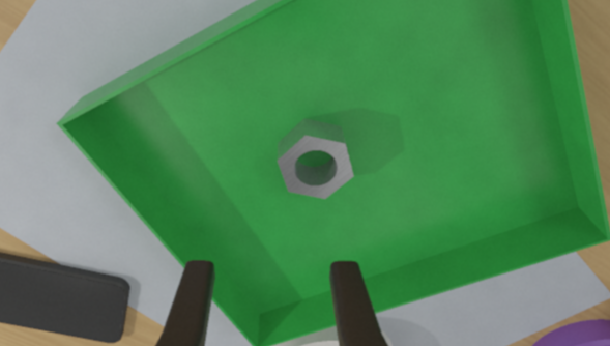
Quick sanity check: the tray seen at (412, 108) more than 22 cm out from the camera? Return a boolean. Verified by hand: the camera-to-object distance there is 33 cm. True
